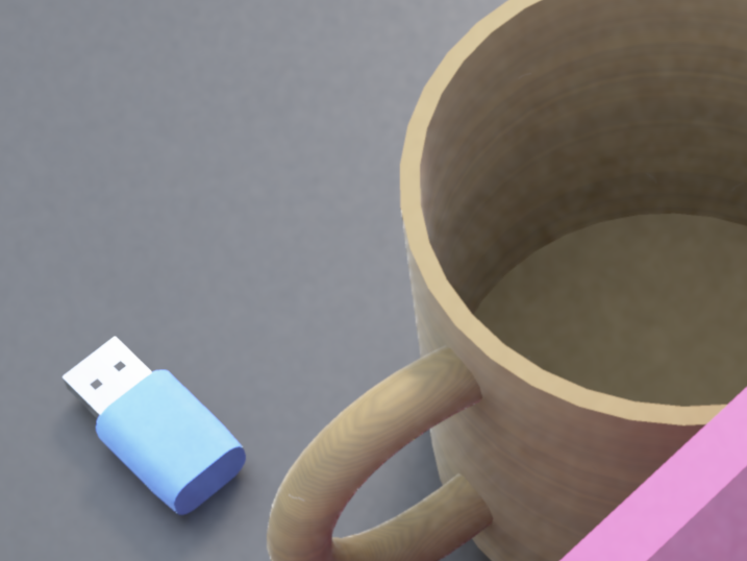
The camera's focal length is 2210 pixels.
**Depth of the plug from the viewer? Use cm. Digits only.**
38.6

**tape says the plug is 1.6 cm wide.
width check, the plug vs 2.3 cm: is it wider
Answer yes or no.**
No.

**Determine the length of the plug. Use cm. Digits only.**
3.4

